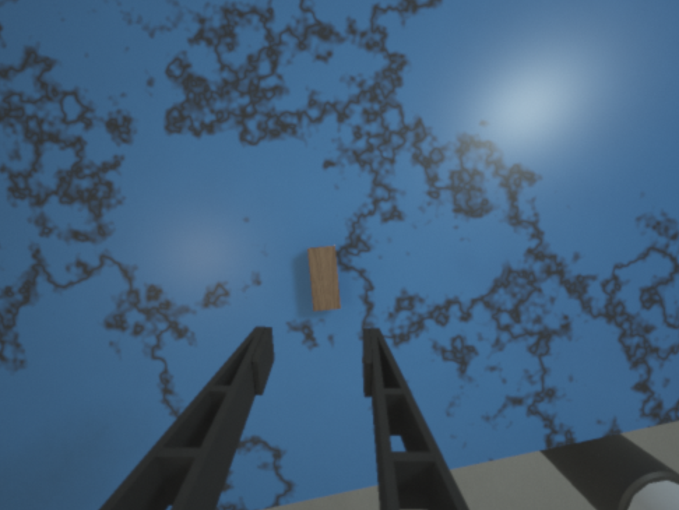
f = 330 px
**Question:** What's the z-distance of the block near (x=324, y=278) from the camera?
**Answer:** approximately 31.1 cm

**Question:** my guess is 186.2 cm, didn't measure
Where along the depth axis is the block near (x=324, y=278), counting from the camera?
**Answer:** approximately 31.1 cm

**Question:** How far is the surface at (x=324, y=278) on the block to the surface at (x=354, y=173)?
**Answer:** approximately 10.8 cm

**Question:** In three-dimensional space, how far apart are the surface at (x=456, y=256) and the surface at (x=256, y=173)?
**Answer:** approximately 21.6 cm

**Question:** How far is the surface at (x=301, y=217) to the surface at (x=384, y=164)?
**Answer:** approximately 9.8 cm

